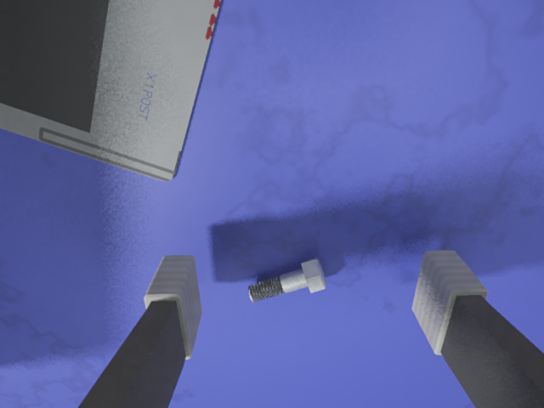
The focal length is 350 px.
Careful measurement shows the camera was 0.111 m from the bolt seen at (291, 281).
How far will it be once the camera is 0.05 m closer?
0.061 m.
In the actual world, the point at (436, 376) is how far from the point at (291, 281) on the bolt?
~0.081 m.
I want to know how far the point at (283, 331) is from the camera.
~0.13 m.
